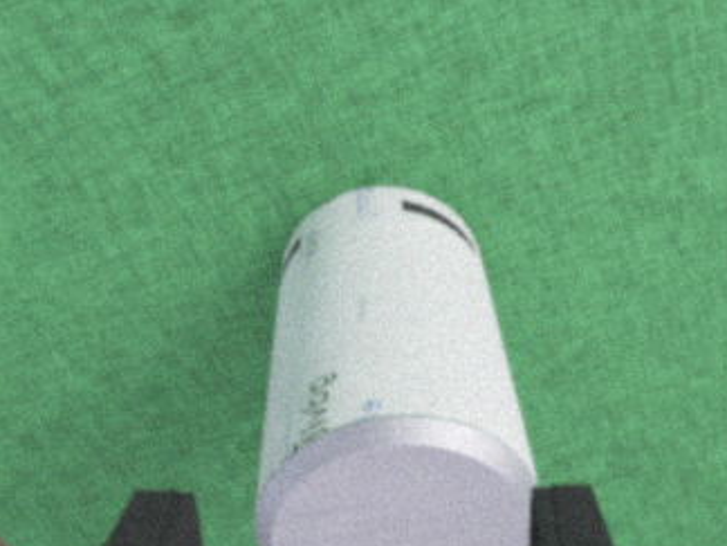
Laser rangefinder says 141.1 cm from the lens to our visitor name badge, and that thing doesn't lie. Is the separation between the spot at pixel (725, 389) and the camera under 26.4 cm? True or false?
false
